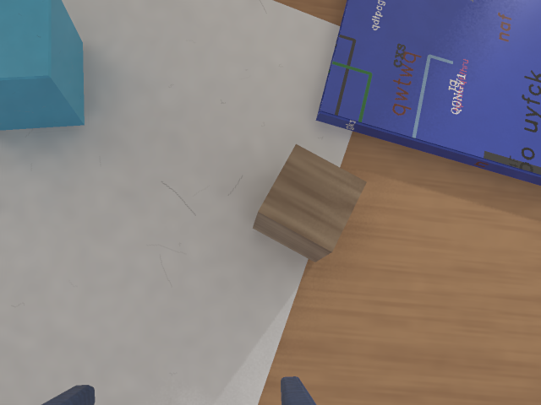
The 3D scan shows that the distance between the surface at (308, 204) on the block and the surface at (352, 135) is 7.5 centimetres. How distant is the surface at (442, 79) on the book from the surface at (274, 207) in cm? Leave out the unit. 13.8
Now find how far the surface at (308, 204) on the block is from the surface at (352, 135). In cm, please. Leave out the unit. 7.5
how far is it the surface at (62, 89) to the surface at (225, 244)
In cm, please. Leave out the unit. 10.9
